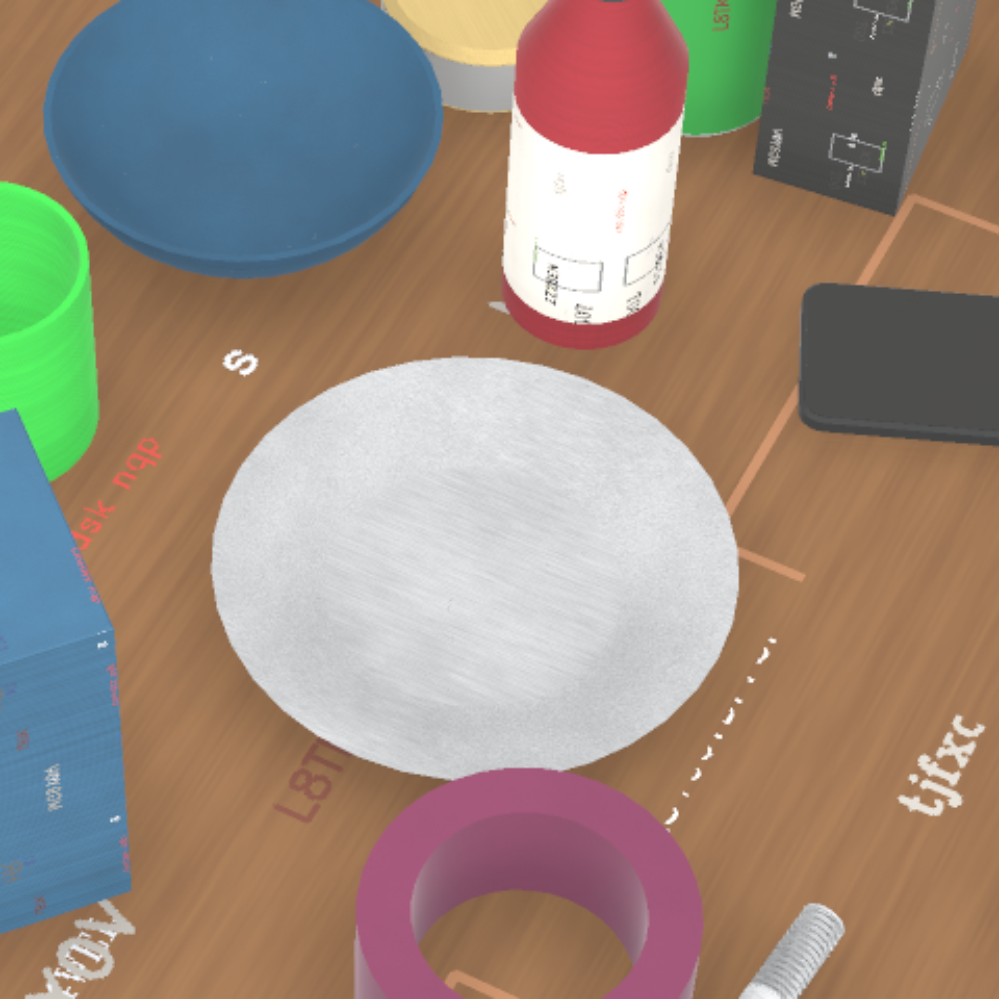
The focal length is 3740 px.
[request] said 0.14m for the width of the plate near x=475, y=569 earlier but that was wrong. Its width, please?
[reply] I'd say 0.18m.
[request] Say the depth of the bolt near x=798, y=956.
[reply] It's 1.22m away.
